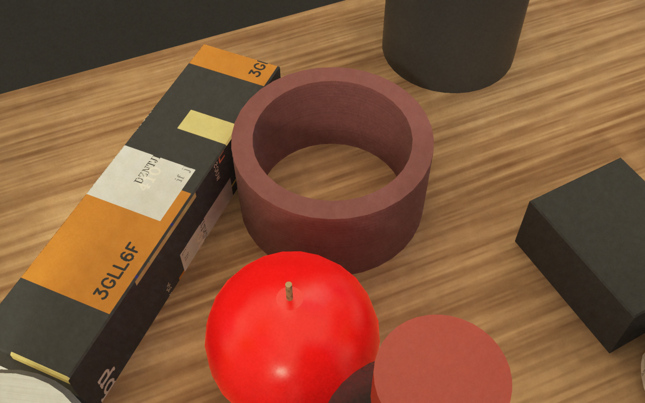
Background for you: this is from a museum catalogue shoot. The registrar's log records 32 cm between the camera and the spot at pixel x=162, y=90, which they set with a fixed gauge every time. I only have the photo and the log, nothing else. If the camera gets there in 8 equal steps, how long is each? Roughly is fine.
Going by the figure you gave, it's 4 cm.

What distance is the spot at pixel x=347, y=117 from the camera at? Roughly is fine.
29 cm from the camera.

